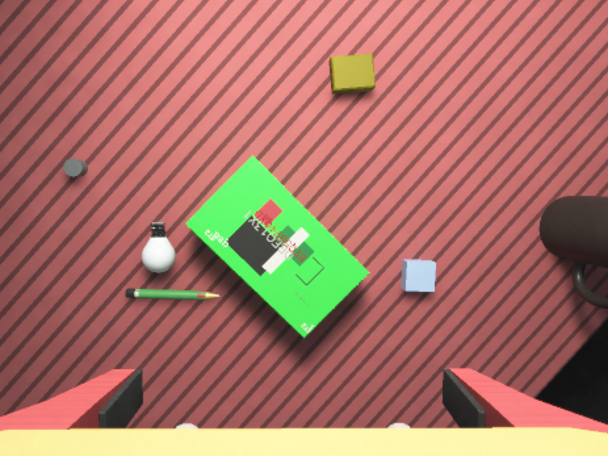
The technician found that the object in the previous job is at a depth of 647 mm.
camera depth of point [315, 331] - 442 mm
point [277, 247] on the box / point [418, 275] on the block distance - 148 mm
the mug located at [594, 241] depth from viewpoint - 375 mm
